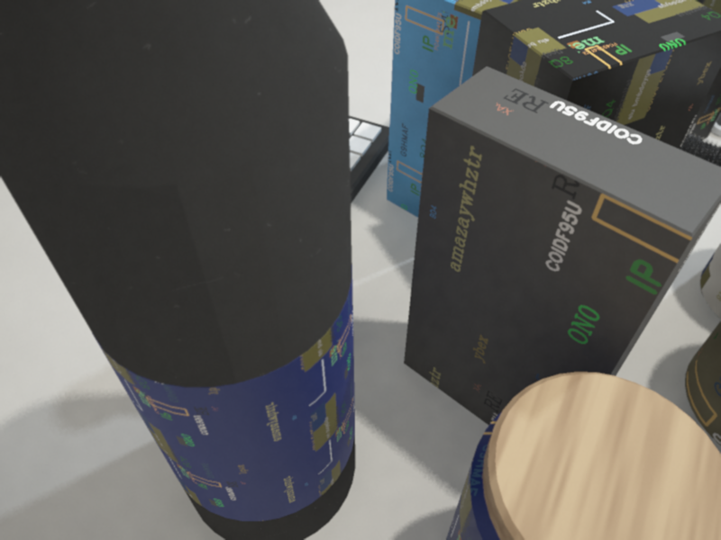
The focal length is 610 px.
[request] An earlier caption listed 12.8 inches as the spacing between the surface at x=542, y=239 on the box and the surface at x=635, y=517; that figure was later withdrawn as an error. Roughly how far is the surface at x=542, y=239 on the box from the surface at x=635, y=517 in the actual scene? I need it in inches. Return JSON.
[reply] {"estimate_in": 3.8}
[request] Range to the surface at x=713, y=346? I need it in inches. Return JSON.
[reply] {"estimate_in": 12.6}
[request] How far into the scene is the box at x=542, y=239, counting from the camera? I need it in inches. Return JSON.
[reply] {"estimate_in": 8.9}
